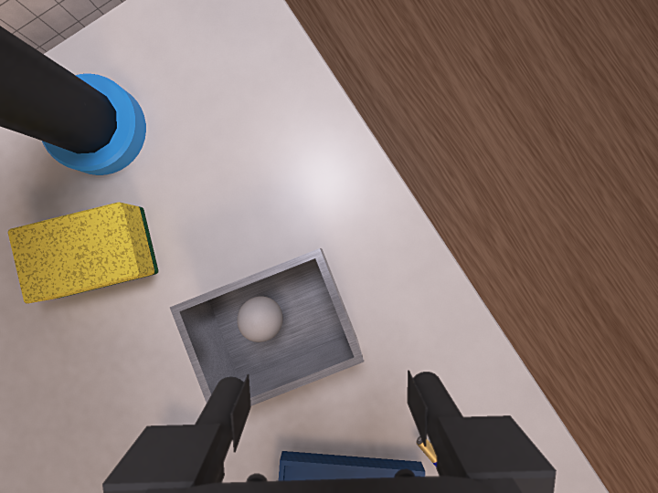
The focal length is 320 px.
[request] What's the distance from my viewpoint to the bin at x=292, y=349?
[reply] 30.3 centimetres from the camera.
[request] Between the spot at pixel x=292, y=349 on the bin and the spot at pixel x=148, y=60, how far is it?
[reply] roughly 31.2 centimetres
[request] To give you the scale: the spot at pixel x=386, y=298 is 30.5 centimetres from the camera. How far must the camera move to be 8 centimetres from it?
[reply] That would be 22.5 centimetres.
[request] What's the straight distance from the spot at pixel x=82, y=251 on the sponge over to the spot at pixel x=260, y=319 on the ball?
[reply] Straight line: 16.4 centimetres.
